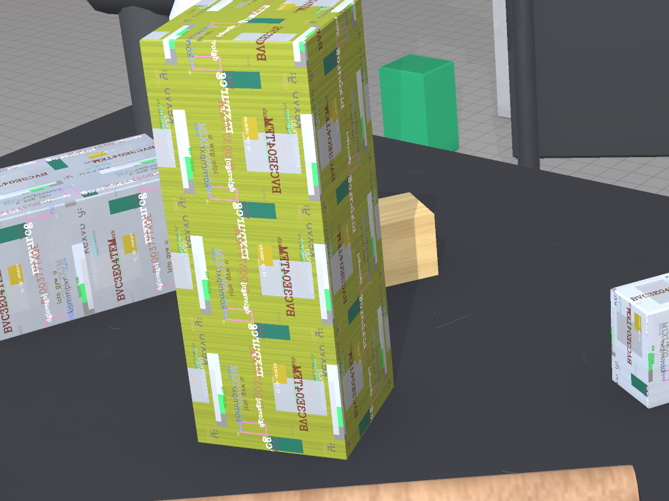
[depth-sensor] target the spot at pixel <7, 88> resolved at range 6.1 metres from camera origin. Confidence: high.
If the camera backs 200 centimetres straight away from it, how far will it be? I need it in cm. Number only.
810
